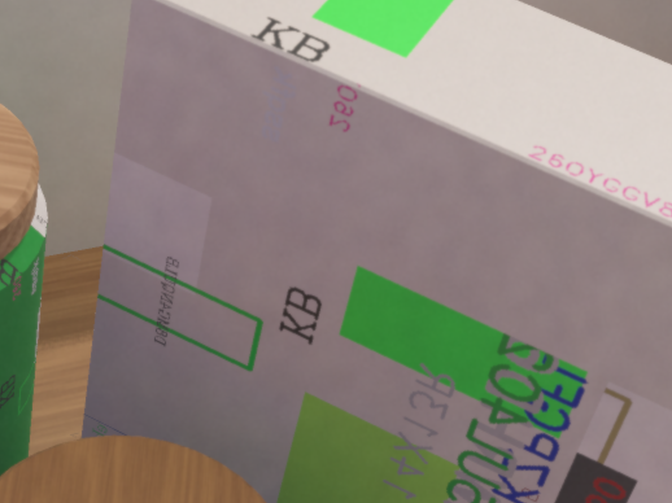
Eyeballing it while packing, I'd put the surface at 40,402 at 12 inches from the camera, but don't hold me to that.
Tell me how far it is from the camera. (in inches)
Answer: ~22 inches
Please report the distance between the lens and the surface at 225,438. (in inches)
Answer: ~18 inches
